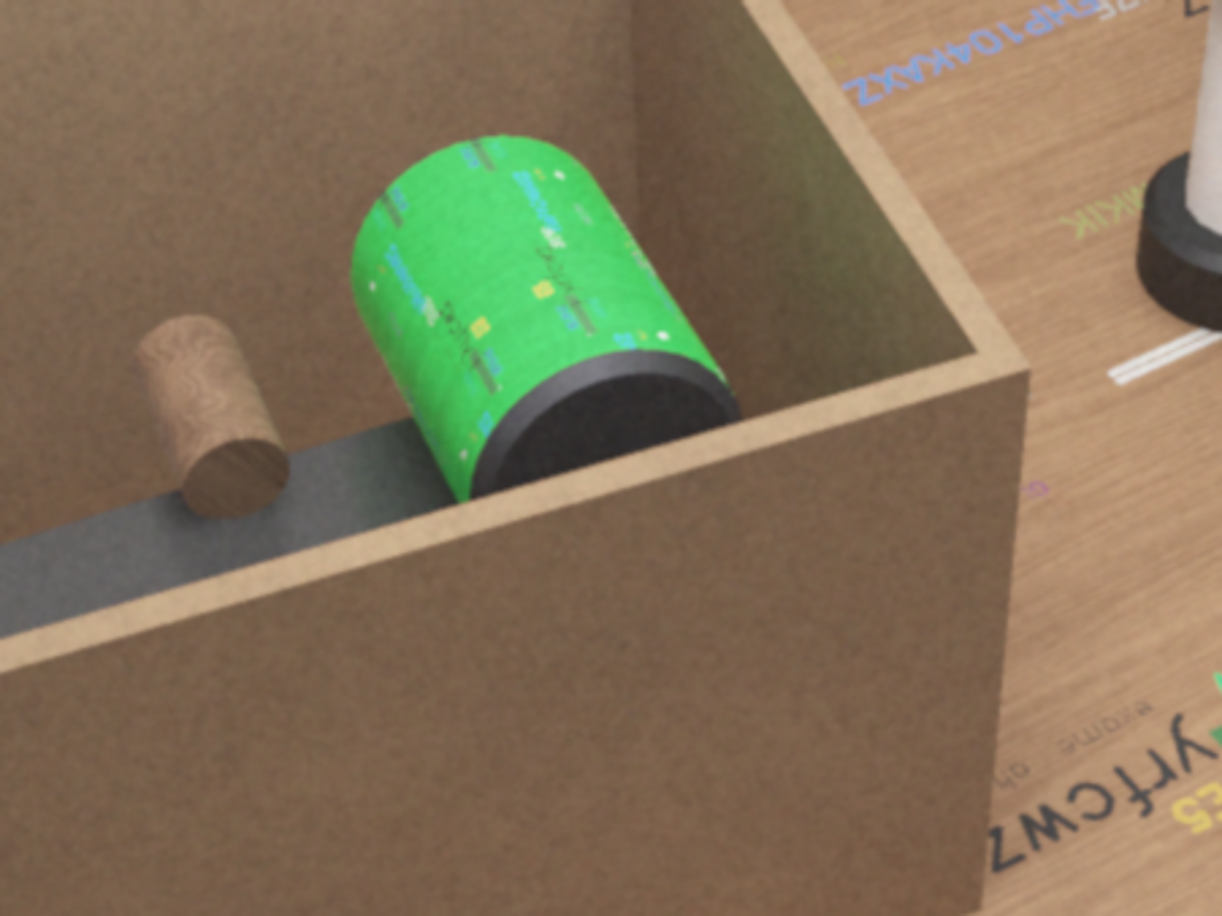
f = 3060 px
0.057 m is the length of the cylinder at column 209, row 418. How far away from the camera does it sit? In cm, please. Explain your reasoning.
Physical size = 5.7 cm (your figure)
Edges: (167, 321), (251, 512)
Size in the image = √((251 − 167)² + (512 − 321)²) = 209 px
Distance from the camera = focal length × physical size ÷ size in the image = 3060 × 5.7 ÷ 209 = 83.5 cm
